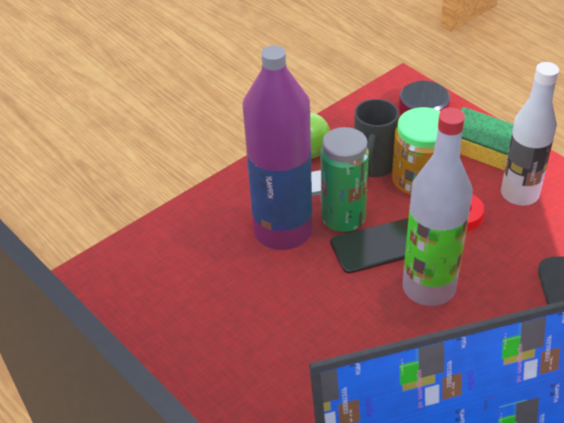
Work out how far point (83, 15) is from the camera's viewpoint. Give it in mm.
~3383 mm

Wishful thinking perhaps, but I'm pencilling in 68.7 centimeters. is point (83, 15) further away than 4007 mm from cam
No

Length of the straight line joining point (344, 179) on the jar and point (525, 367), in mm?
~391 mm

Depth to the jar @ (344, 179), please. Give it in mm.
~1210 mm

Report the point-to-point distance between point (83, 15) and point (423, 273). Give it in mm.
~2564 mm

